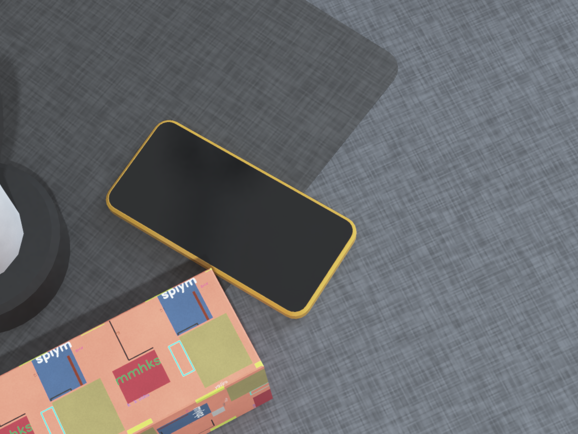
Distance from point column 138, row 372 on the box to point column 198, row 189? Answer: 143 mm
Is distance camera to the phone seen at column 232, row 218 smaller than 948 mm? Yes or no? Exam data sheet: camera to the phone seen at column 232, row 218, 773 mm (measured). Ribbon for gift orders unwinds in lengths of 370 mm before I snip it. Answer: yes
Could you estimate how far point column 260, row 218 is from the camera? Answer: 772 mm
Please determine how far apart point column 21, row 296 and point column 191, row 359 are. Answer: 118 mm
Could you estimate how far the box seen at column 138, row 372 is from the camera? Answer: 678 mm
